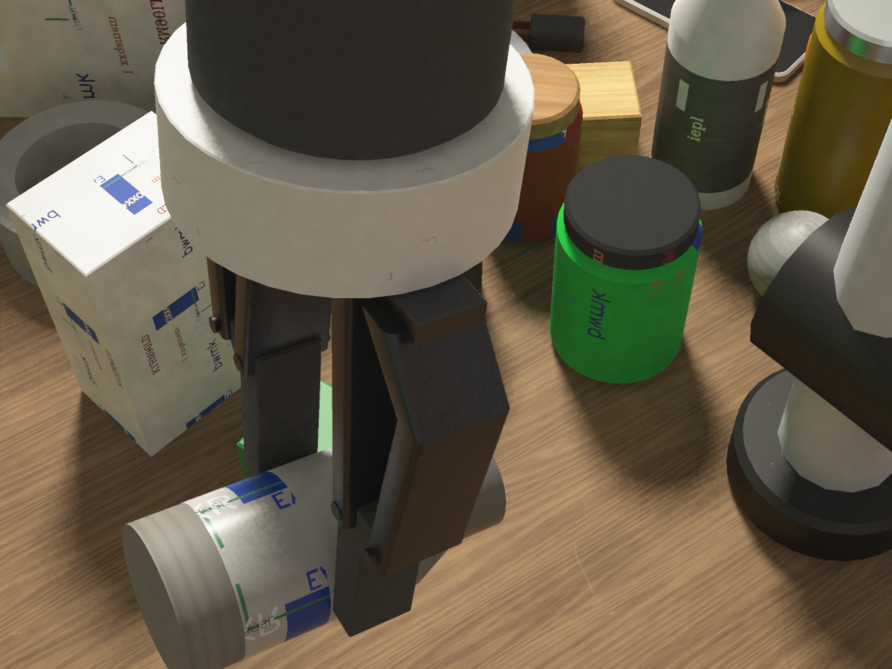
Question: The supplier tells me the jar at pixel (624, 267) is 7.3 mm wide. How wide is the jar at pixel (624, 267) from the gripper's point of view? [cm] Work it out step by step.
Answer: 7.3 mm can't be right, so I'll go by the picture.
Depth ≈ 70.4 cm
Edges: (554, 255), (693, 282)
Span in the image = sqrt((693 - 554)^2 + (282 - 255)^2) = 142 px
Focal length ≈ 1360 px
True span = depth * span in the image / focal length = 70.4 * 142 / 1360 = 7.4 cm
